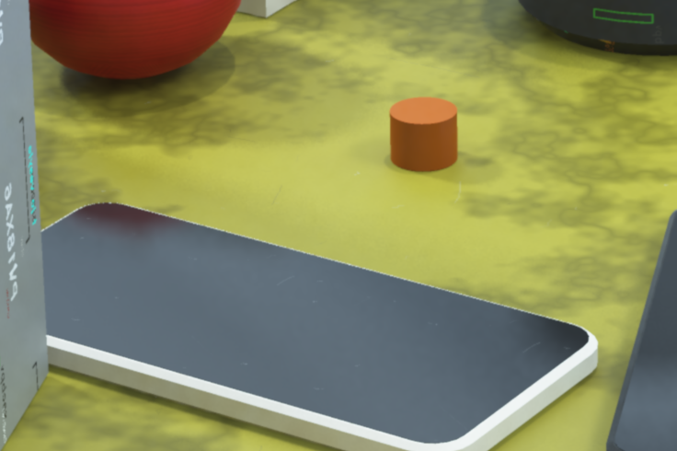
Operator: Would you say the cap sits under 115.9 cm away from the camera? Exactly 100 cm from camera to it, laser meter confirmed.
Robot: yes
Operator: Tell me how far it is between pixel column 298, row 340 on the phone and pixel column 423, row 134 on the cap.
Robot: approximately 10 cm
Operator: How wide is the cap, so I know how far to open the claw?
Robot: approximately 1.5 cm
